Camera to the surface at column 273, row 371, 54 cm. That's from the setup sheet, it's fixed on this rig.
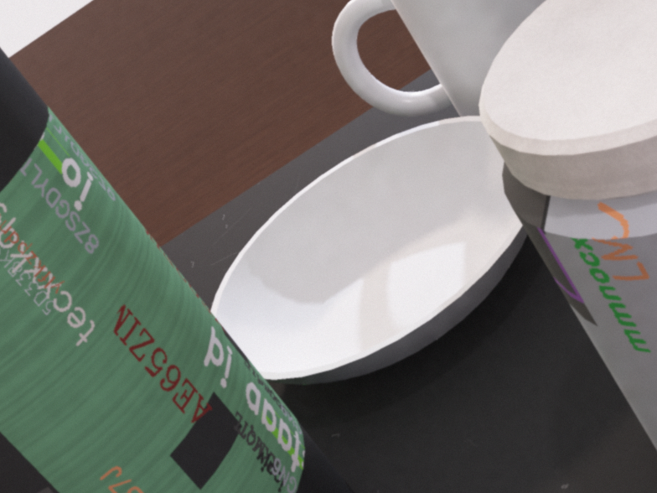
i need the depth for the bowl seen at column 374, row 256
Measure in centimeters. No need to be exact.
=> 60 cm
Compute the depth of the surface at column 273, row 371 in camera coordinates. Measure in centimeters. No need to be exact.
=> 54 cm
